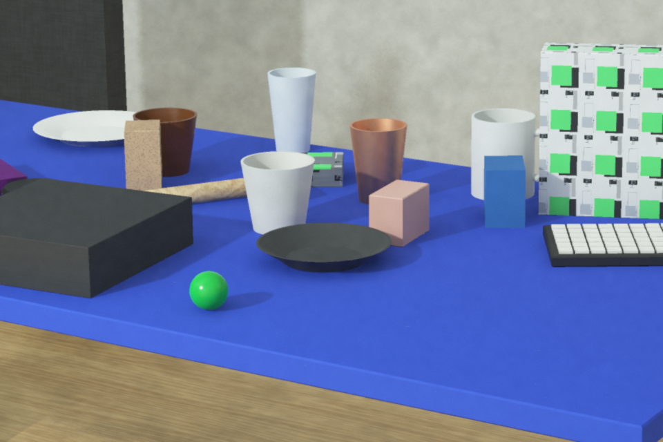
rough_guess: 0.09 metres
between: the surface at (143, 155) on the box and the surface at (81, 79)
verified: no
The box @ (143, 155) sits 2.84 metres from the camera.
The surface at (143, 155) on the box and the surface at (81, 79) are 1.49 metres apart.
